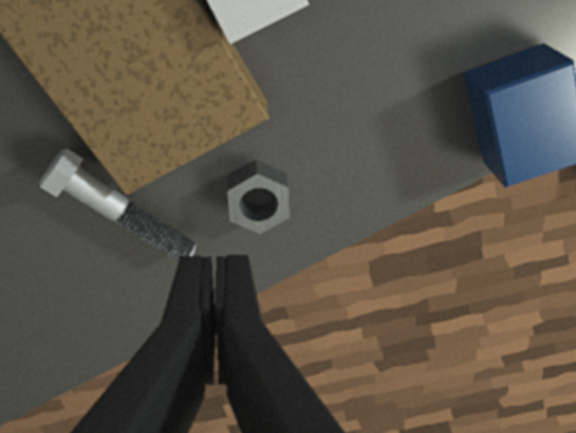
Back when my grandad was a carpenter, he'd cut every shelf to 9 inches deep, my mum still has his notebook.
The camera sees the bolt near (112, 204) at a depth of 10 inches.
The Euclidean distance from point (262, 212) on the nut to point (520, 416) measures 8 inches.
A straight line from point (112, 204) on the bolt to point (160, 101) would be 2 inches long.
